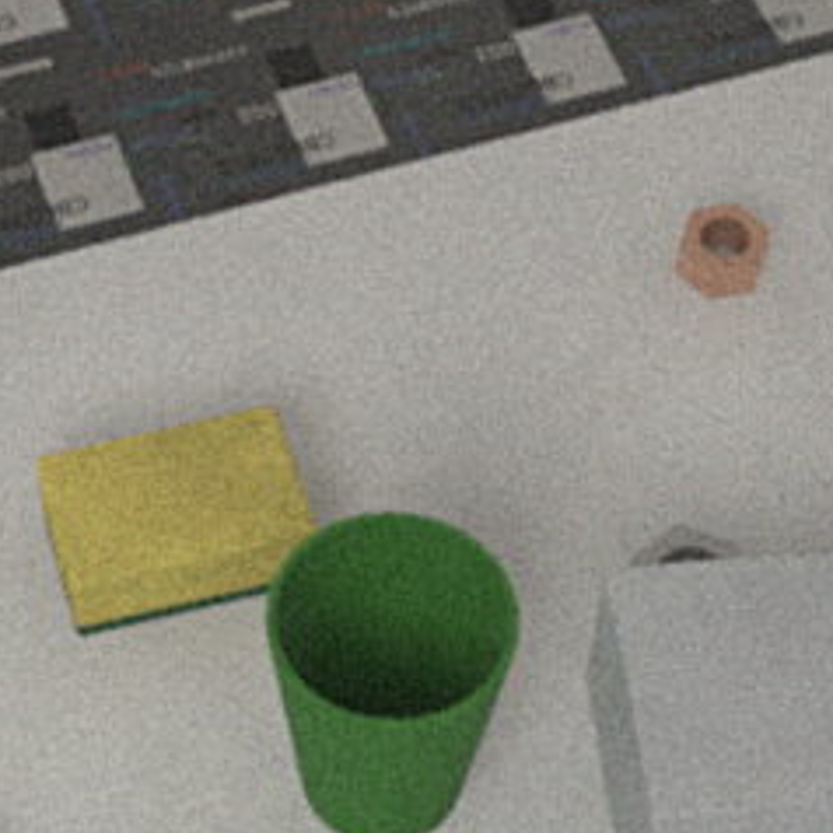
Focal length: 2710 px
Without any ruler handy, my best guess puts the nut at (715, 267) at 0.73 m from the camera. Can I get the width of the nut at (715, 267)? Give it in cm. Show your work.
Depth ≈ 105.2 cm
Edge pixels: (681, 241), (762, 261)
Span in the image = √((762 − 681)² + (261 − 241)²) = 83 px
Actual span = depth × span in the image ÷ focal length = 105.2 × 83 ÷ 2710 = 3.2 cm
